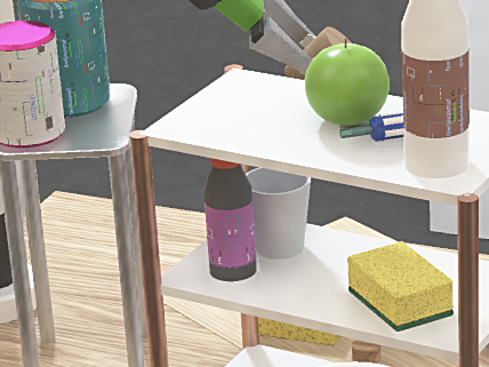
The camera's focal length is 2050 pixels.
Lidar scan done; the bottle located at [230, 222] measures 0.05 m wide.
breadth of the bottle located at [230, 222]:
0.05 m
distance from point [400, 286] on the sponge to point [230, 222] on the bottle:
0.2 m
